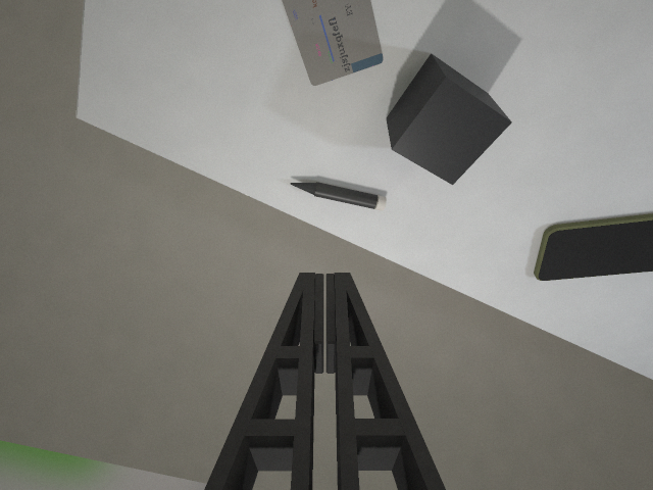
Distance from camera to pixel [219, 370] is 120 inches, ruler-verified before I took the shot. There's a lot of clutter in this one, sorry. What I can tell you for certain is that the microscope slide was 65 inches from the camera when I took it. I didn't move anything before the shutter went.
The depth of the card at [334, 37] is 13 inches.
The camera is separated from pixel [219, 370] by 120 inches.
